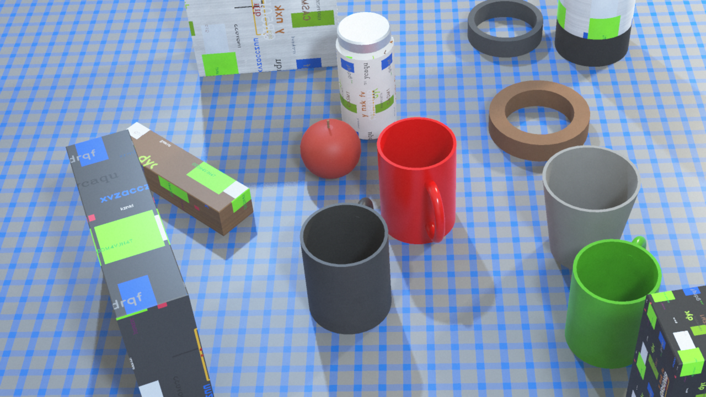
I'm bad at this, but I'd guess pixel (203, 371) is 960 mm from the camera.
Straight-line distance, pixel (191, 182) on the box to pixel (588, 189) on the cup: 406 mm.
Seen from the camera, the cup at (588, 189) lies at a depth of 1081 mm.
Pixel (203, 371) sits 929 mm from the camera.
